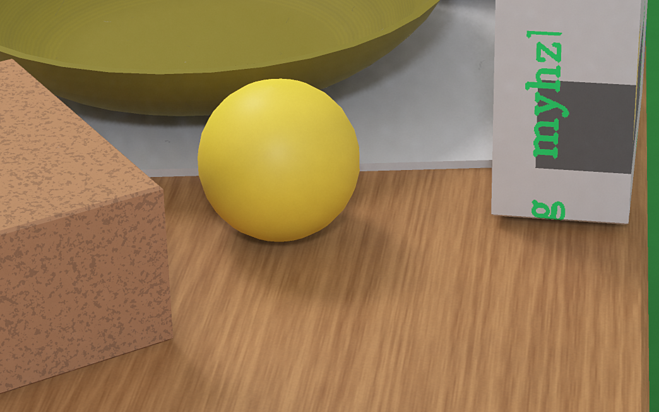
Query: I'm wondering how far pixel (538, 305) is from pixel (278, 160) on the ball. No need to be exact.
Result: about 8 centimeters
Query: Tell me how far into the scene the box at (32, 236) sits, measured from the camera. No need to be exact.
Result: about 48 centimeters
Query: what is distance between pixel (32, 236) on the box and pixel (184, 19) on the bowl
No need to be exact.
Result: about 22 centimeters
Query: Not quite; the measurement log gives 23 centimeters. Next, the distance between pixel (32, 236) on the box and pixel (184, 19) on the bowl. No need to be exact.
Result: 23 centimeters
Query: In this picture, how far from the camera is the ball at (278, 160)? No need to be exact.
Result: about 56 centimeters
